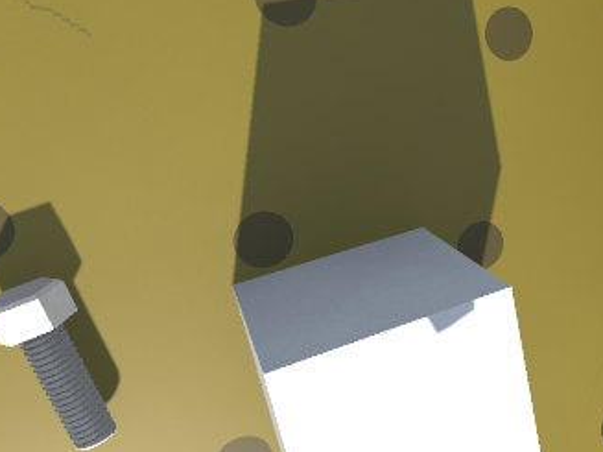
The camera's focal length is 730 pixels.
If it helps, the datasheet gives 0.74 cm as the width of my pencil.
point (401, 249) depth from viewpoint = 15.9 cm.
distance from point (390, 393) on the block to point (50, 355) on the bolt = 6.5 cm.
